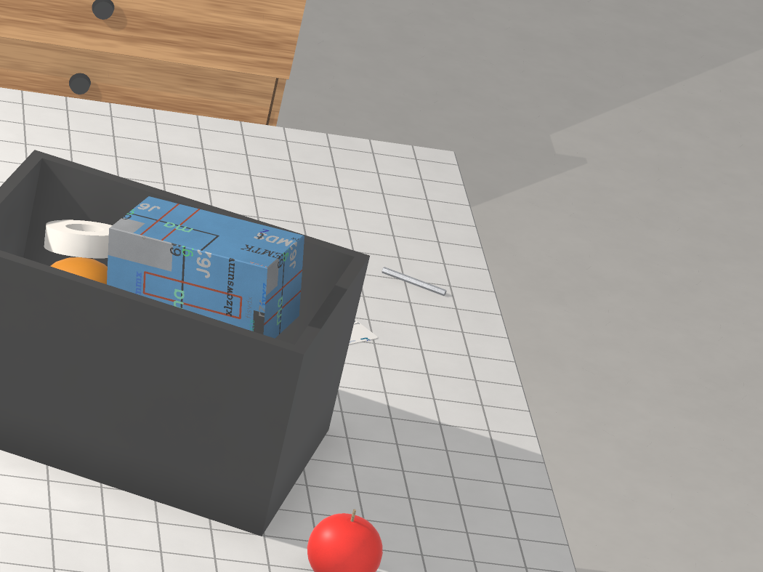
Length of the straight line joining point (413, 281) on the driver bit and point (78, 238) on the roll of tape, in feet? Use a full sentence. A string stretched from point (413, 281) on the driver bit to point (78, 238) on the roll of tape would measure 1.6 feet.
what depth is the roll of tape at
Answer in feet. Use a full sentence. The camera sees the roll of tape at a depth of 10.1 feet.
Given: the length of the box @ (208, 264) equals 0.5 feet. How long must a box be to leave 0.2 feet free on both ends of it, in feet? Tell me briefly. That would be 0.9 feet.
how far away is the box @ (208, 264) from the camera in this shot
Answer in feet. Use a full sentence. In camera coordinates, the box @ (208, 264) has a depth of 9.4 feet.
